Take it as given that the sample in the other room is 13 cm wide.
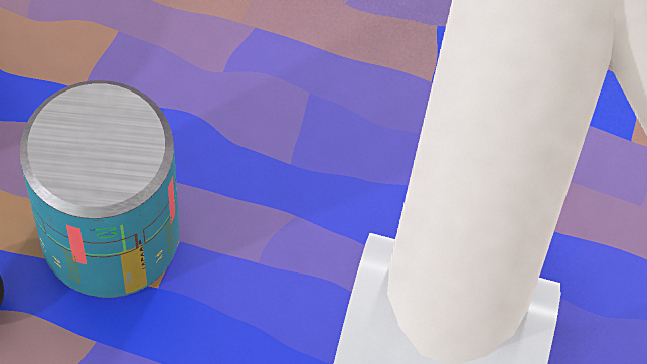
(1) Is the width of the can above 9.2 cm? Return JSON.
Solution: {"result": false}
